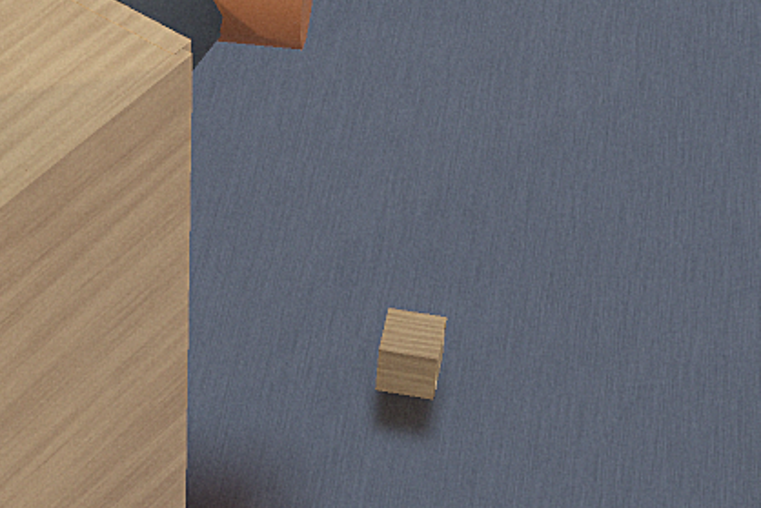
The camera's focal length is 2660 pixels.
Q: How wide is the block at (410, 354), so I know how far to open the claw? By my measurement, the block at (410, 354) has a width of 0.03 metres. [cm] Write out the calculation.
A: True span = 3.0 cm (your figure)
There's nothing to calculate: the width is 3.0 cm.
